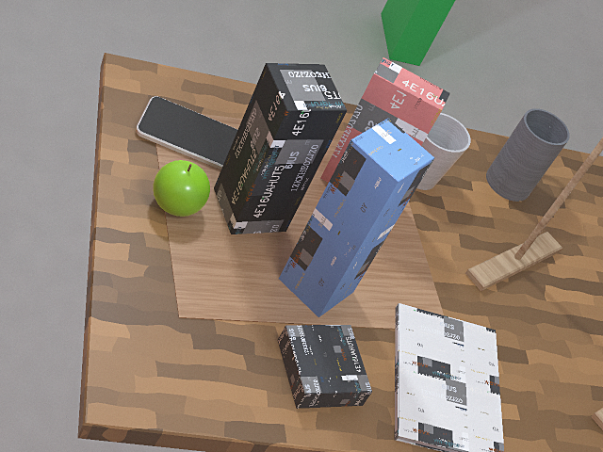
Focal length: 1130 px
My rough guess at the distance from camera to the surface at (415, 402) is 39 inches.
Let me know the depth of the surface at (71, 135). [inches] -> roughly 100.2 inches
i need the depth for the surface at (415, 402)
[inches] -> roughly 48.1 inches
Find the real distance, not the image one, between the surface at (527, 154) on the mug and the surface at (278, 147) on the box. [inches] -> roughly 16 inches
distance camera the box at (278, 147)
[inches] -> roughly 47.4 inches
